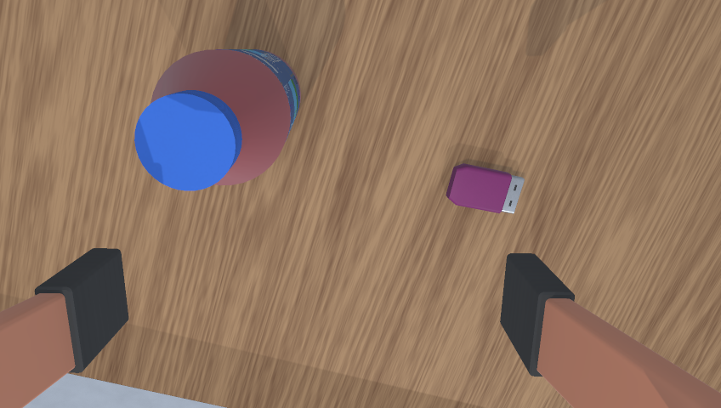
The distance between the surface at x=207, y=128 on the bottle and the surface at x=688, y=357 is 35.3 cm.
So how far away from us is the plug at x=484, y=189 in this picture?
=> 27.8 cm.
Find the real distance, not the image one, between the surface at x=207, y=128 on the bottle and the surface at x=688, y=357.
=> Using the given value, 35.3 cm.
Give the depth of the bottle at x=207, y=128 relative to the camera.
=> The depth is 12.6 cm.
